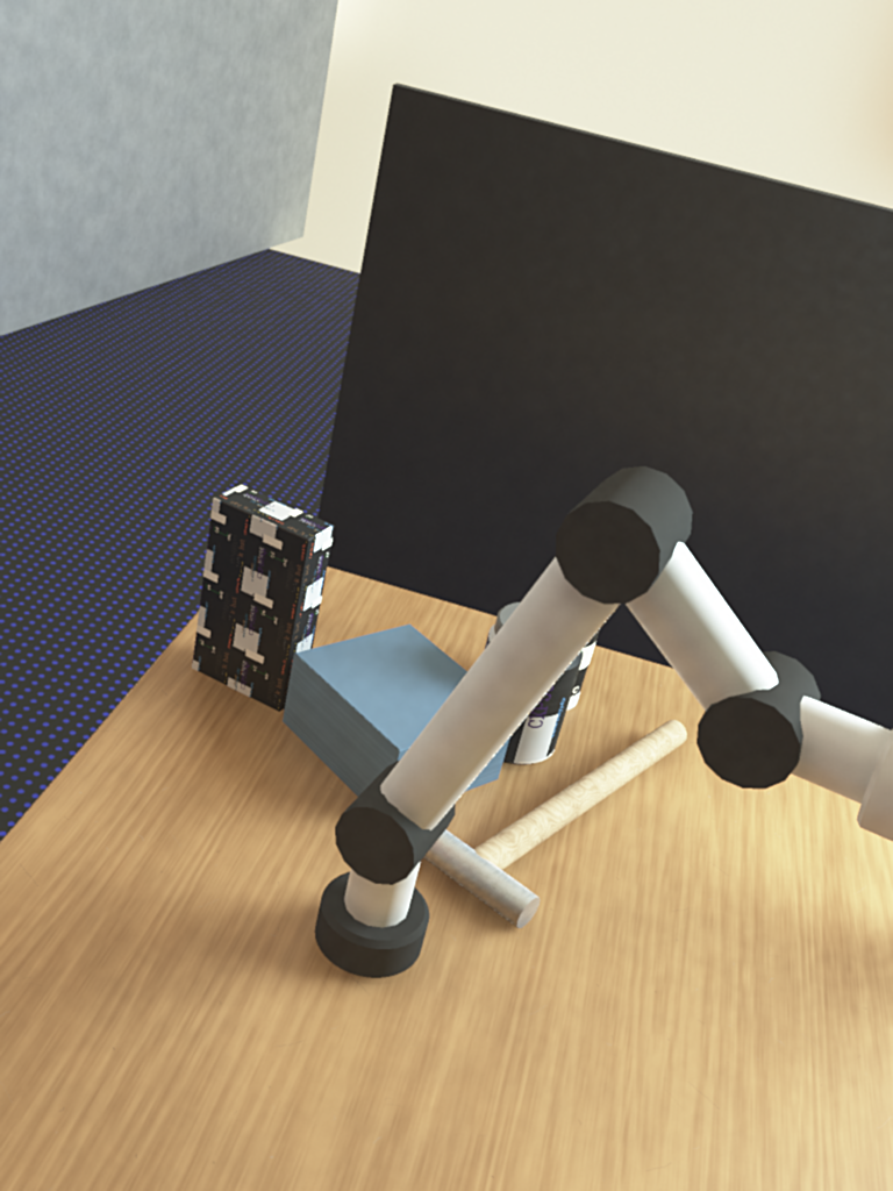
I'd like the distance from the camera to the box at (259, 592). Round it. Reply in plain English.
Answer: Estimated at 106 cm.
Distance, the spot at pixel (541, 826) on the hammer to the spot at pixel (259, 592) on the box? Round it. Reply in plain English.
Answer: I get 30 cm.
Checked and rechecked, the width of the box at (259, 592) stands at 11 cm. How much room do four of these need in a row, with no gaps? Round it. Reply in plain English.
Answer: That comes to 44 cm.
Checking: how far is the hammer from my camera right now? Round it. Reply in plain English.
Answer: That's 108 cm.
